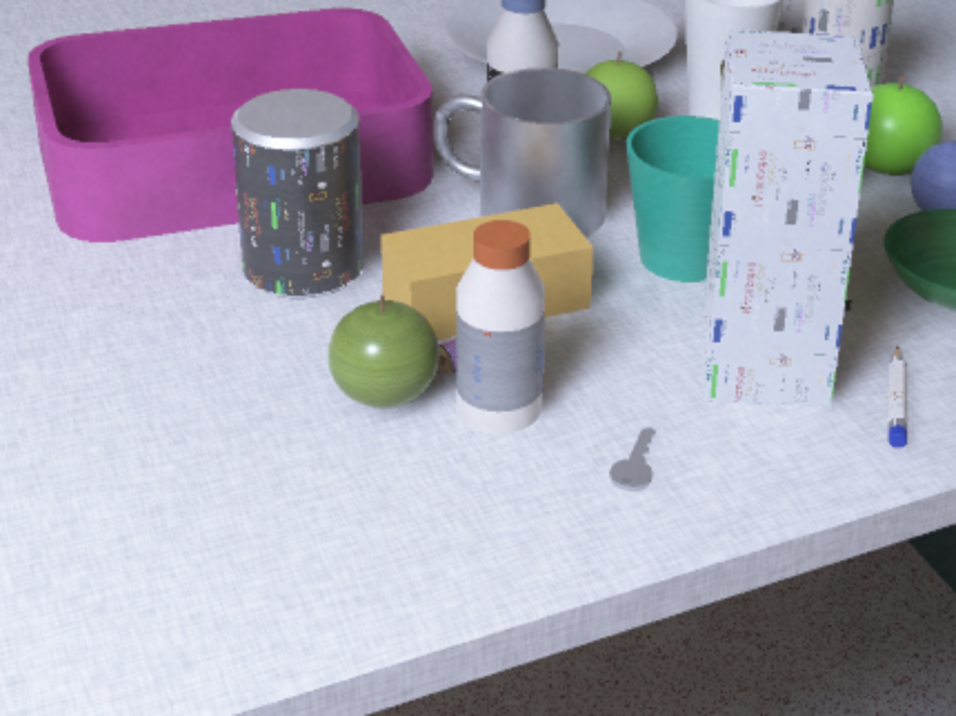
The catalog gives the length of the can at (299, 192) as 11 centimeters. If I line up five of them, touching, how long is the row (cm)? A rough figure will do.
55

